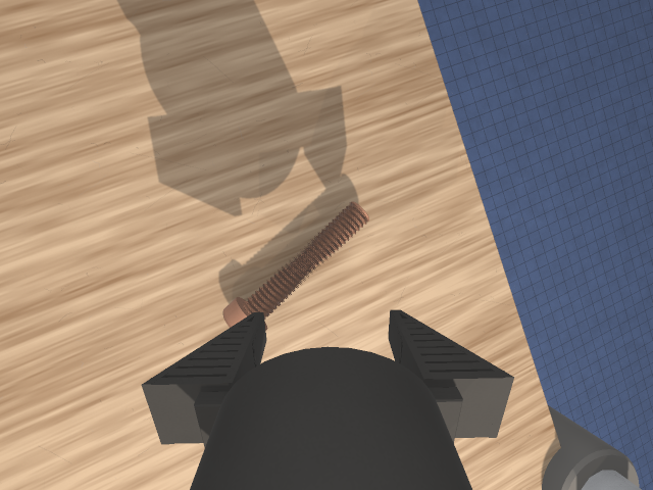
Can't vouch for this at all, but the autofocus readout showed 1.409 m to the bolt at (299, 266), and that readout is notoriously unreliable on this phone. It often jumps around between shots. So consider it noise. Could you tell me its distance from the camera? Roughly 0.201 m.
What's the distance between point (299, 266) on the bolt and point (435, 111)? That's roughly 0.166 m.
